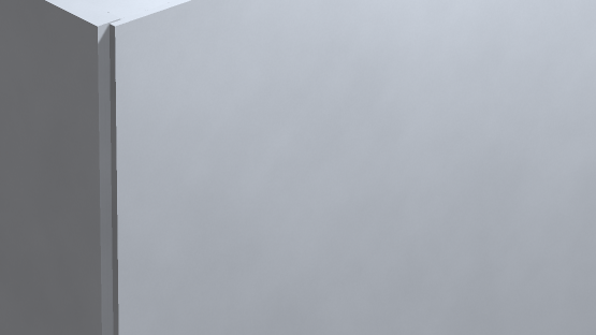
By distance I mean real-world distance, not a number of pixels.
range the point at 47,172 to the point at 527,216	0.25 meters
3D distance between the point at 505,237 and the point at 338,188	0.11 meters
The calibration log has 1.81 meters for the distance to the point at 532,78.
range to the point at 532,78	1.81 meters
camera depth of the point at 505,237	1.83 meters
